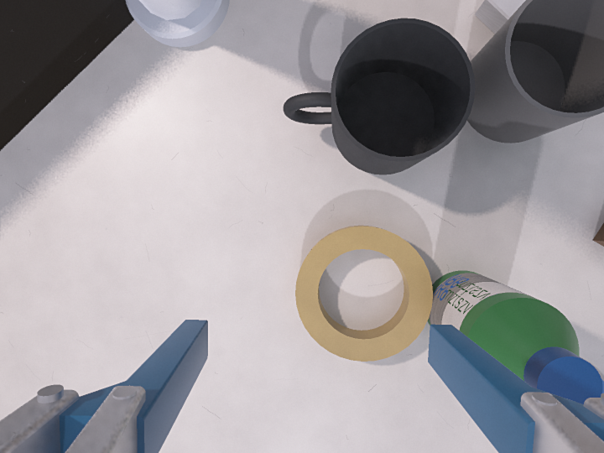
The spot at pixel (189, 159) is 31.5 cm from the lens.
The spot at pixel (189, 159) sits 31.5 cm from the camera.
